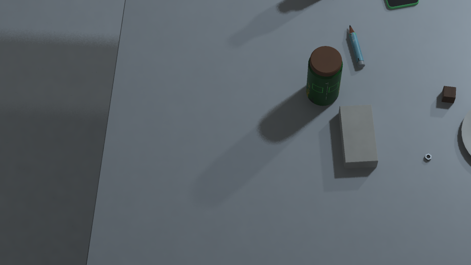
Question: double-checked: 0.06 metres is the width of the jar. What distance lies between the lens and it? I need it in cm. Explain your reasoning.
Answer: Actual size = 6.0 cm (your figure)
Edges: (307, 74), (341, 77)
Size in the image = √((341 - 307)² + (77 - 74)²) = 34 px
Focal length ≈ 1000 px
Distance from the camera = focal length · actual size / size in the image = 1000 · 6.0 / 34 = 176.5 cm
